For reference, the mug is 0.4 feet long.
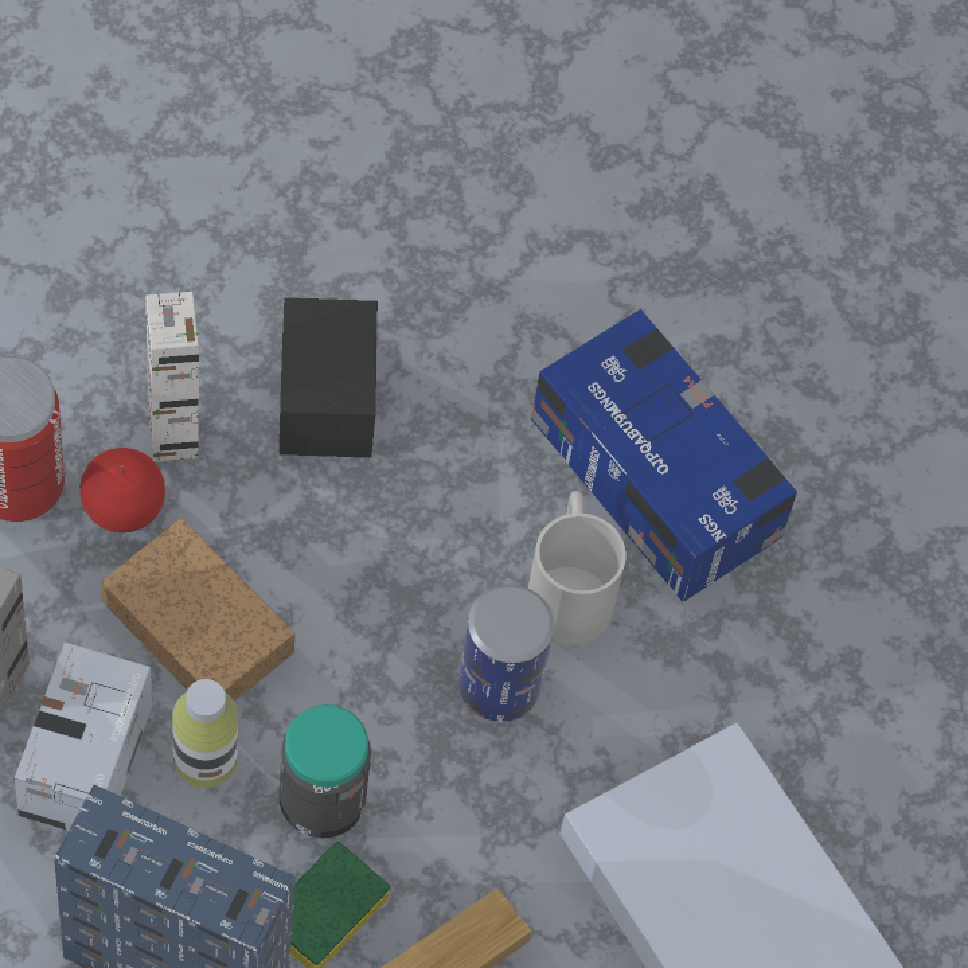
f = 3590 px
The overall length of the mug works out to 0.4 feet.
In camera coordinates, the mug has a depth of 11.1 feet.
